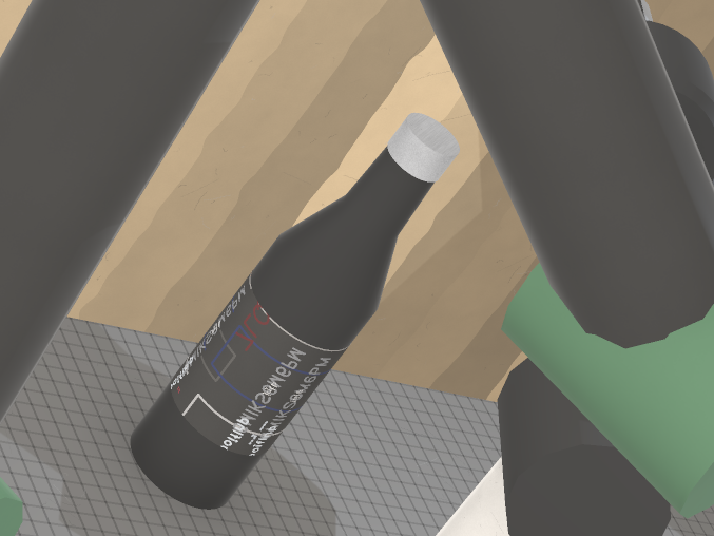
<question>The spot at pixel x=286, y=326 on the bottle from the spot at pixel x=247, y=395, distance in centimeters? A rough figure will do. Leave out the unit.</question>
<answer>4</answer>
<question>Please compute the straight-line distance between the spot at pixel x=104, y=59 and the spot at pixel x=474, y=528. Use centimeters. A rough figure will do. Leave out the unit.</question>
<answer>53</answer>
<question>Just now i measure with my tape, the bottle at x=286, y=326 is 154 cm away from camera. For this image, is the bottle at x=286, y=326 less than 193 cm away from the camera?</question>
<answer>Yes</answer>
